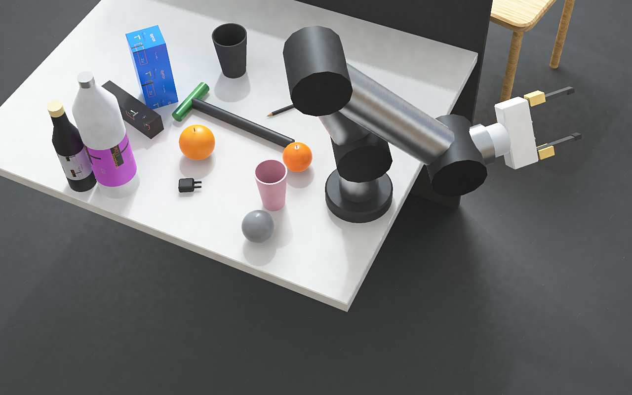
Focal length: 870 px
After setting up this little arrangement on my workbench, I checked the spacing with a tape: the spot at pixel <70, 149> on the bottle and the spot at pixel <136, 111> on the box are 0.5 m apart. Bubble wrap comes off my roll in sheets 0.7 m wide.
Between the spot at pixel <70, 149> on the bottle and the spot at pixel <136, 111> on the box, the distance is 0.5 m.
